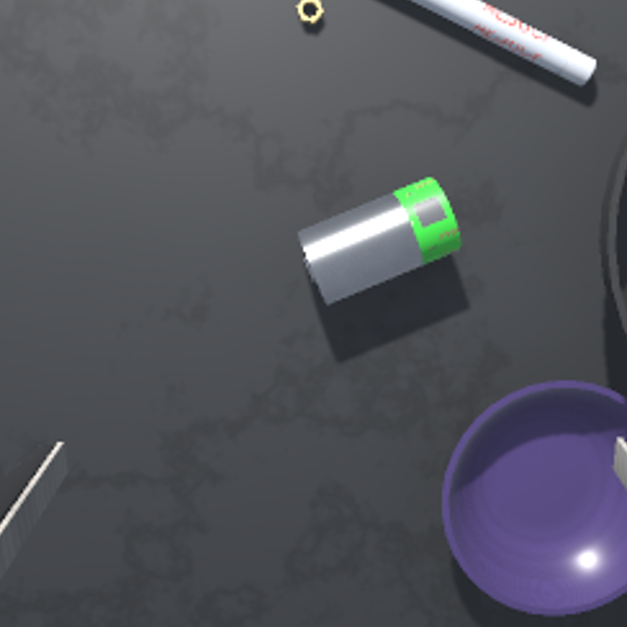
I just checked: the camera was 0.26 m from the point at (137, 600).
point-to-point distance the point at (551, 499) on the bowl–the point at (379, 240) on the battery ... 0.118 m
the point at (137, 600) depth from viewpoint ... 0.26 m
